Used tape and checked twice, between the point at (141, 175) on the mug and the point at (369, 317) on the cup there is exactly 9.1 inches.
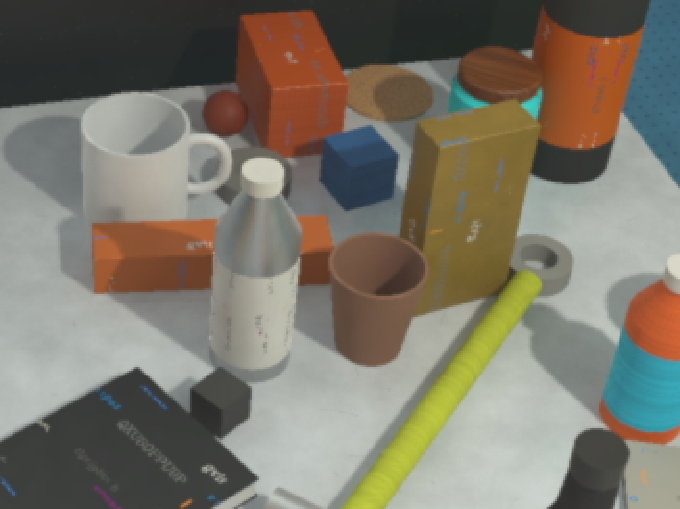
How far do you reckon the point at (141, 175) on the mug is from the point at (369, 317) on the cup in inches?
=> Straight line: 9.1 inches.
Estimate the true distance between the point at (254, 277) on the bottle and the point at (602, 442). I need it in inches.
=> It comes to 13.4 inches.
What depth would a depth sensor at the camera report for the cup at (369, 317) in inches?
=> That's 45 inches.
